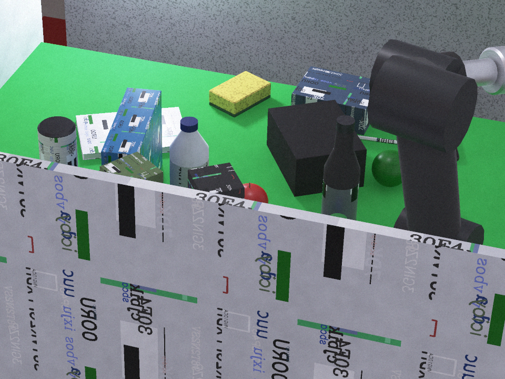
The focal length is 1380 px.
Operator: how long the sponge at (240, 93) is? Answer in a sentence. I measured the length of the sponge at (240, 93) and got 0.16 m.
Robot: It's 0.16 m.
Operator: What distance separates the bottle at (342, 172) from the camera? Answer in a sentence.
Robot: That's 3.13 m.
